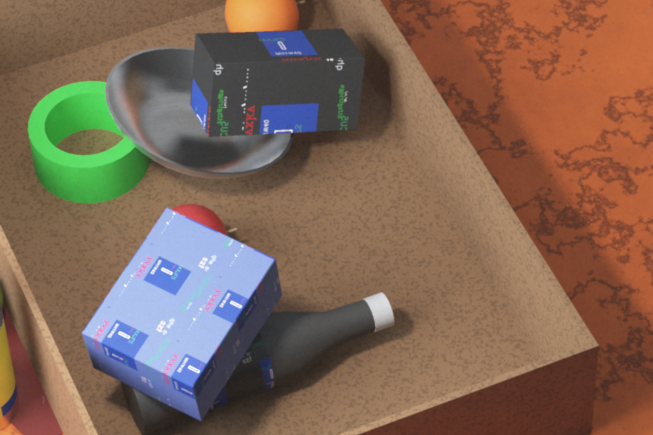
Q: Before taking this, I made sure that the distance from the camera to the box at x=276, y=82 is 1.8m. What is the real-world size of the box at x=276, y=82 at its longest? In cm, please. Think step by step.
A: Depth = 180.0 cm (from the question)
Opposite edges: (192, 85), (362, 79)
Size in the image = √((362 - 192)² + (85 - 79)²) = 170 px
Focal length ≈ 2650 px
Actual size = depth · size in the image / focal length = 180.0 · 170 / 2650 = 11.5 cm
